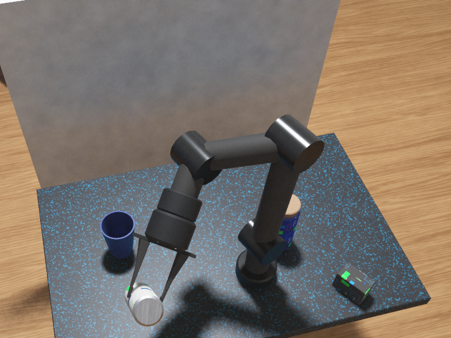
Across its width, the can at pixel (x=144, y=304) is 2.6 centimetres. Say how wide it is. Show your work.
Actual size ≈ 2.6 cm (from the question)
There's nothing to calculate: the width is 2.6 cm.
